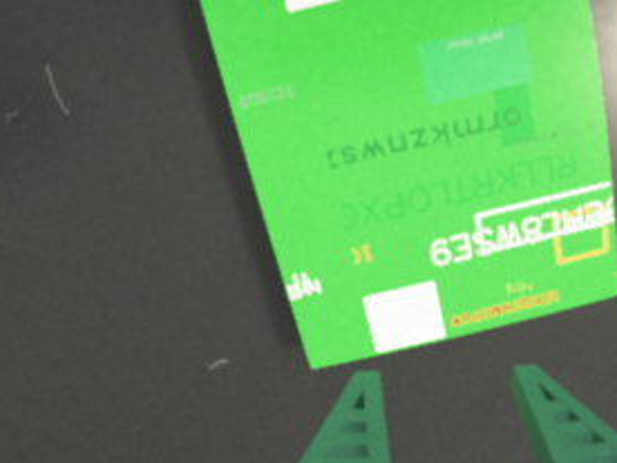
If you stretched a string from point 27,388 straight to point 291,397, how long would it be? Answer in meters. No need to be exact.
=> 0.11 m
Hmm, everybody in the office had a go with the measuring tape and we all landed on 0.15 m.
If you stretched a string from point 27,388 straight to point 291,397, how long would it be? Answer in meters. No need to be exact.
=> 0.15 m
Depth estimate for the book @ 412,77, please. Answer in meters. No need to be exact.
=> 0.29 m
